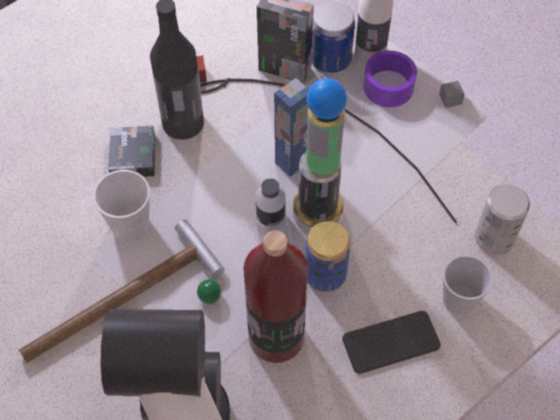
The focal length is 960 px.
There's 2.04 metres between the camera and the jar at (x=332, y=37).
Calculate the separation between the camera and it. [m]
2.04 metres
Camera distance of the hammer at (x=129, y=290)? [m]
1.83 metres
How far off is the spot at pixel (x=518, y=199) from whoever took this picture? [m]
1.8 metres
